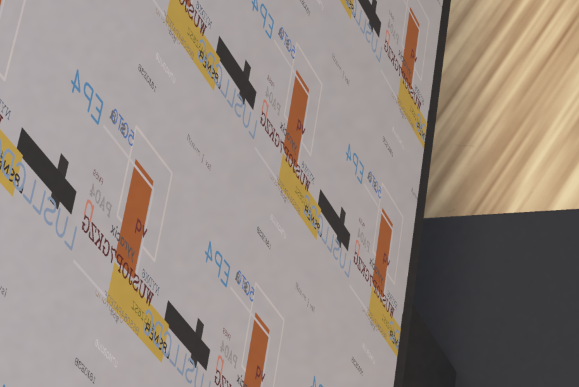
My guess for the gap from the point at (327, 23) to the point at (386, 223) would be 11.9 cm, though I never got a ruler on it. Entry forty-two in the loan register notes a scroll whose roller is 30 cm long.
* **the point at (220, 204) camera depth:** 65.2 cm
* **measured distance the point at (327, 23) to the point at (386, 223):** 9.2 cm
